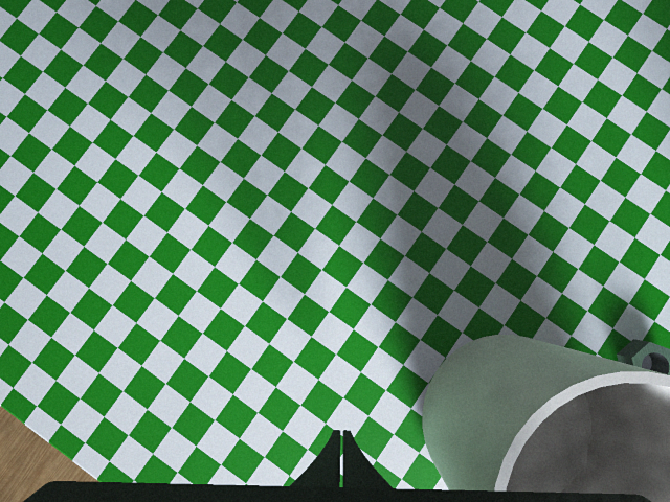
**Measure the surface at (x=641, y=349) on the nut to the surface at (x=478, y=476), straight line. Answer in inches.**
Approximately 4.6 in

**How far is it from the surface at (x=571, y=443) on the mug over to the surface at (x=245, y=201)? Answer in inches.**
Approximately 7.4 in

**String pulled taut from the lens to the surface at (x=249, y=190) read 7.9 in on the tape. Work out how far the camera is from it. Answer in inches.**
7.9 in

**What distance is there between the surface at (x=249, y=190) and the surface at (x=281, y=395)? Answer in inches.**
Approximately 3.9 in

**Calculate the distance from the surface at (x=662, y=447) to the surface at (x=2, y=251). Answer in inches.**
Approximately 11.5 in

